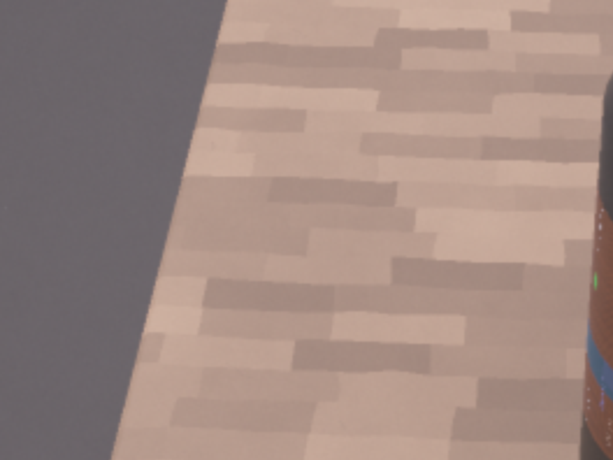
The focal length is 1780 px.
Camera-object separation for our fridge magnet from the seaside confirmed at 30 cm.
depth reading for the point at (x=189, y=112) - 197 cm.
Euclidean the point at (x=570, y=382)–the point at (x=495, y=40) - 16.6 cm.
